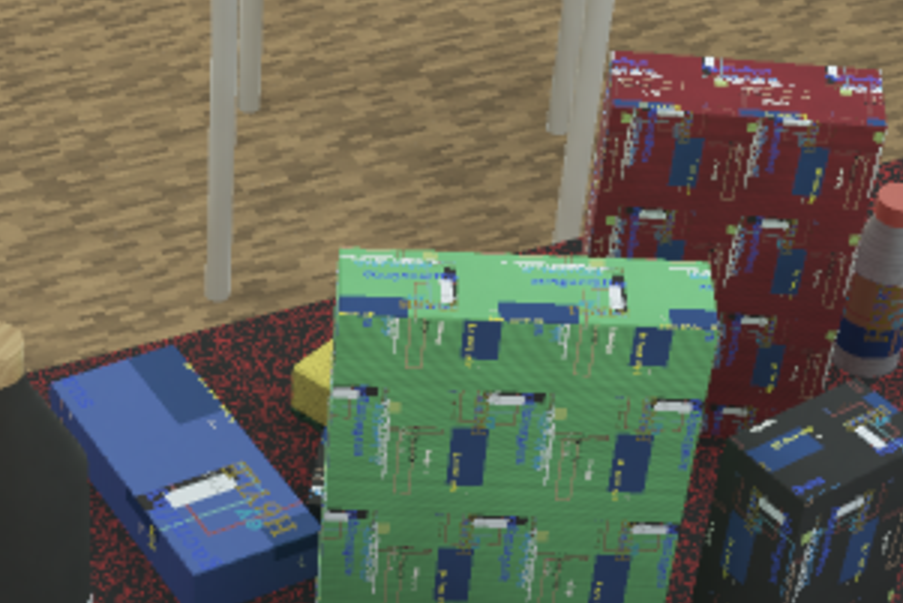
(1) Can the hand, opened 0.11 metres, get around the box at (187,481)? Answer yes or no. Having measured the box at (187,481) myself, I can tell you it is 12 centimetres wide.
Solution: no
